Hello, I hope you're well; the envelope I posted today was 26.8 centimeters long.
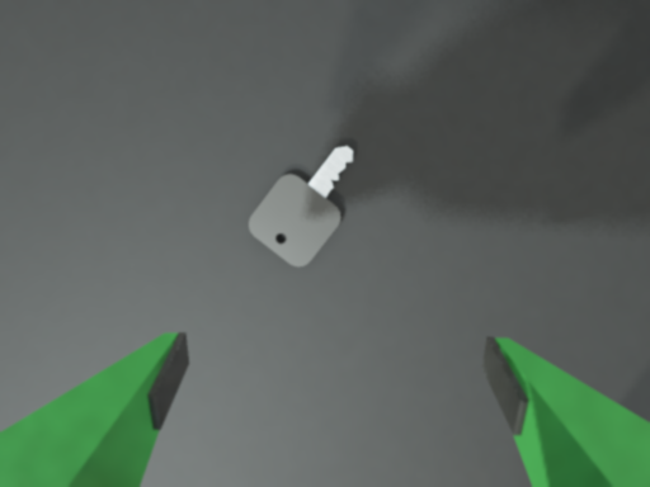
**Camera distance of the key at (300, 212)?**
17.1 centimeters

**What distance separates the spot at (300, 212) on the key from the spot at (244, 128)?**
3.6 centimeters

